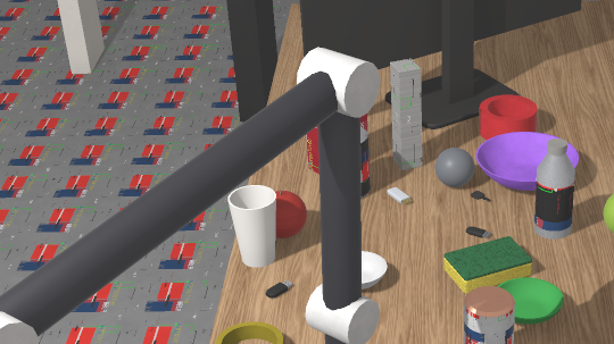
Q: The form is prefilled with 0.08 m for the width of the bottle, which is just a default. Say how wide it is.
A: 0.06 m.
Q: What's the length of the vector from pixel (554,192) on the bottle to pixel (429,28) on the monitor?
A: 0.5 m.
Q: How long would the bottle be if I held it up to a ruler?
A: 0.16 m.
